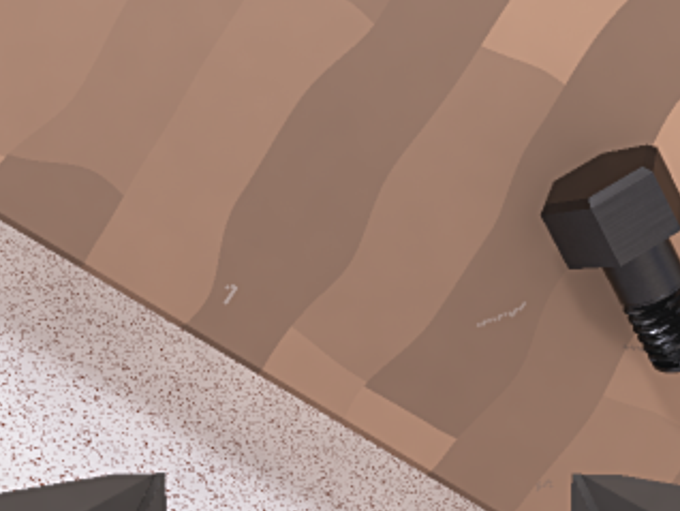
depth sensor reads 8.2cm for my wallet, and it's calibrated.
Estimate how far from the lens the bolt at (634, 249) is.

19.9cm

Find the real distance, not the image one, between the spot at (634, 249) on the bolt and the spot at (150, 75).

10.4cm

